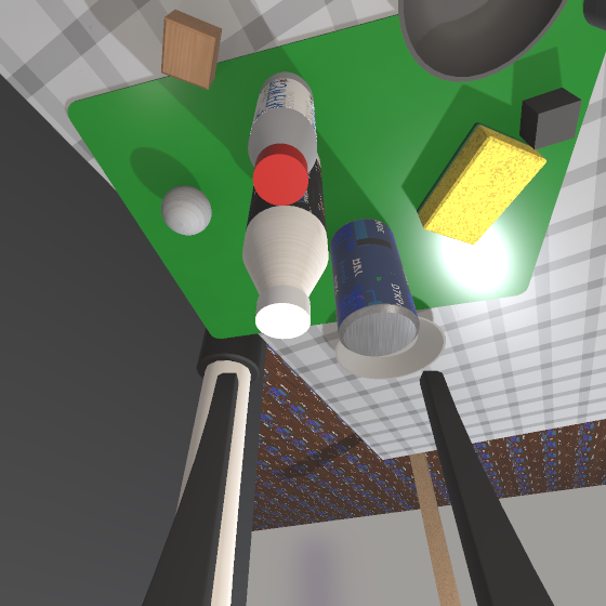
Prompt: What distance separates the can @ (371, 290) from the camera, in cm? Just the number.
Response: 28.3

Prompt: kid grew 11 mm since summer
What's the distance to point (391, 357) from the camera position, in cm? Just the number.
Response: 51.9

